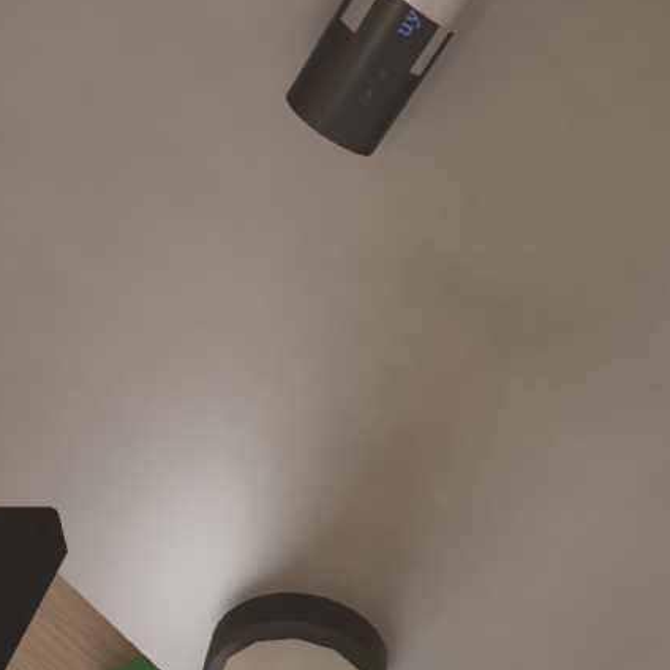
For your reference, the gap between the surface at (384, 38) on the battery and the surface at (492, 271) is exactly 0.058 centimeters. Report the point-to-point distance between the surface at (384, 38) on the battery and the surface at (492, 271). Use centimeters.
It looks closer to 9.9 centimeters, so I'd double-check that 0.058 centimeters.
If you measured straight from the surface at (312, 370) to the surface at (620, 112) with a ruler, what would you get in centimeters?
About 14.8 centimeters apart.
